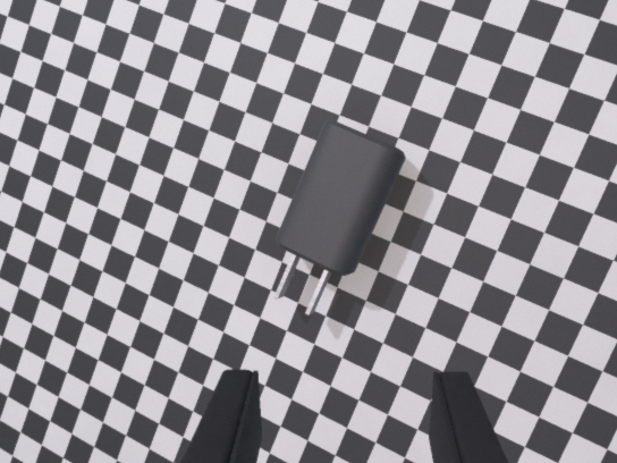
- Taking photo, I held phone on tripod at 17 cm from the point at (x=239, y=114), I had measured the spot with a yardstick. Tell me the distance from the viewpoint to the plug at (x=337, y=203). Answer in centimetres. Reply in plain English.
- 14.5 cm from the camera.
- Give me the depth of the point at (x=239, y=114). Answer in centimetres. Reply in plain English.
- It's 17 cm, as stated.
